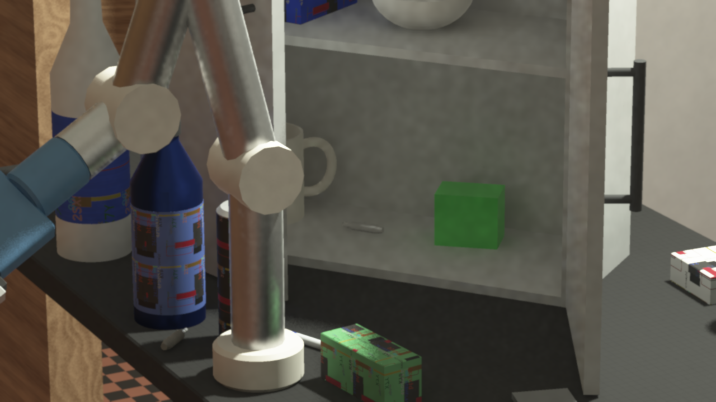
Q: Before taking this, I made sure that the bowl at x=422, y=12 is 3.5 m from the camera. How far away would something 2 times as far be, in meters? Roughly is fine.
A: It works out to 7 m.
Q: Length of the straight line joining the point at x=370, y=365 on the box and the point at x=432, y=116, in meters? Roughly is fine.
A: 0.6 m
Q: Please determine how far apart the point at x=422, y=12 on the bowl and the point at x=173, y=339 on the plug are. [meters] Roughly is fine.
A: I get 0.5 m.
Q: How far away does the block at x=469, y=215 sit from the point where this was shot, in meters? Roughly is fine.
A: 3.6 m.
